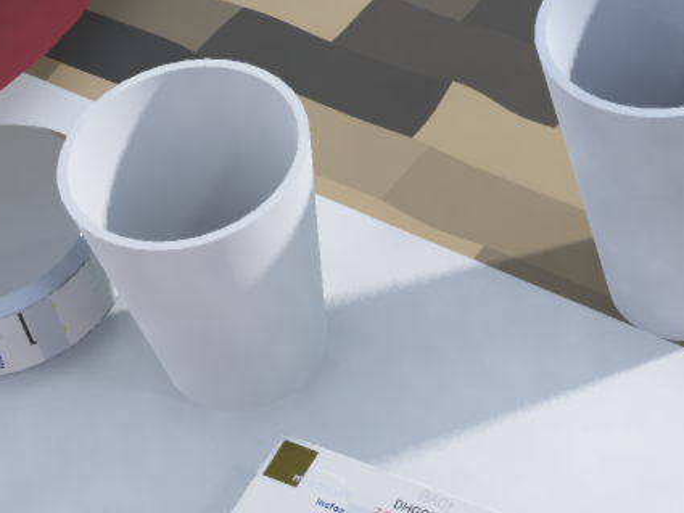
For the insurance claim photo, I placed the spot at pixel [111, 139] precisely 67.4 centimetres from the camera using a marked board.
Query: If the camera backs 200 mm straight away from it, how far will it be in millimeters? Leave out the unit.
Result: 874
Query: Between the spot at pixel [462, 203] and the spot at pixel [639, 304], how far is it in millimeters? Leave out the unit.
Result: 82
